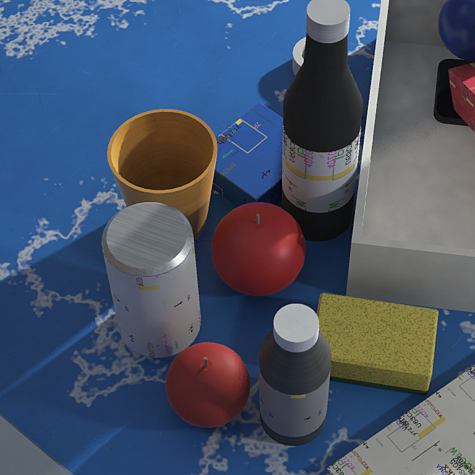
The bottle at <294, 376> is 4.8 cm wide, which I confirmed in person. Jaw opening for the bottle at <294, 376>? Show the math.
Actual size: about 4.8 cm (from the question)
So the width is 4.8 cm.
